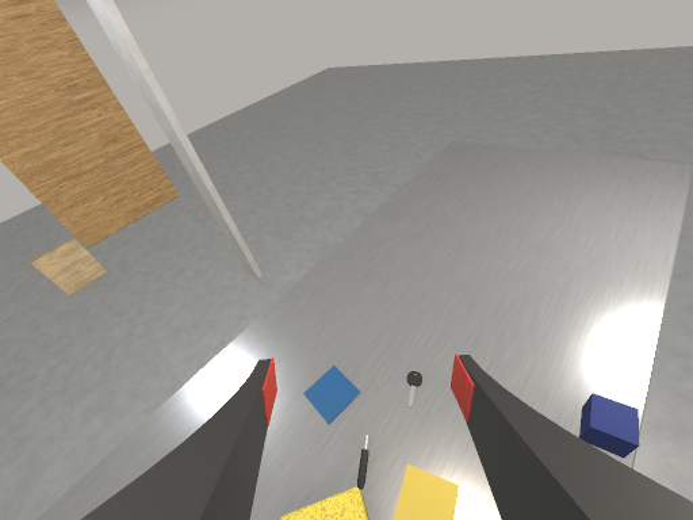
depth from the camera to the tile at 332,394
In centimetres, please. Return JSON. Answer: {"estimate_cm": 46.6}
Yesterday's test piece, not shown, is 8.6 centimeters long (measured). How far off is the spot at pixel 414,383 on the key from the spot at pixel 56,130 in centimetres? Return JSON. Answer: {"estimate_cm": 271.4}
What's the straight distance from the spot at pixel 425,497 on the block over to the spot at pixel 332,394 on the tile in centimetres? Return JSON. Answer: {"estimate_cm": 18.6}
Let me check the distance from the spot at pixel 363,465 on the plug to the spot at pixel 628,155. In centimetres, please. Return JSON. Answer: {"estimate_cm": 233.7}
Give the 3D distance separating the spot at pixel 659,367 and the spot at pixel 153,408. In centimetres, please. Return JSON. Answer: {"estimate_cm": 177.9}
